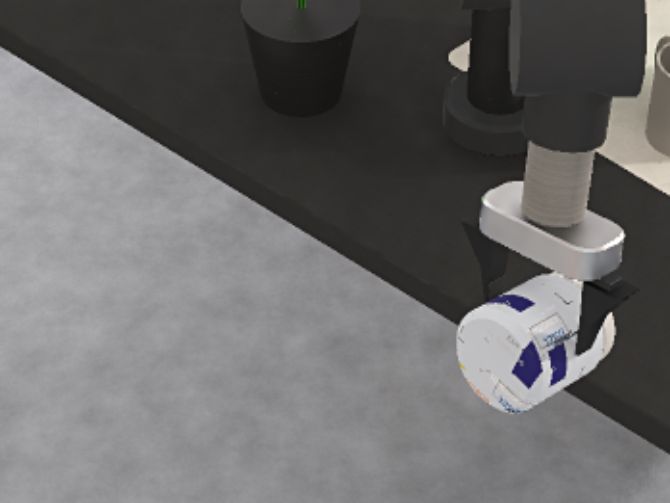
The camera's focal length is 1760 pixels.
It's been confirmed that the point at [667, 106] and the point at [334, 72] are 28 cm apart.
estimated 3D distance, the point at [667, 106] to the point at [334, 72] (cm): 28
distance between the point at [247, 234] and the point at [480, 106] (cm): 108.5
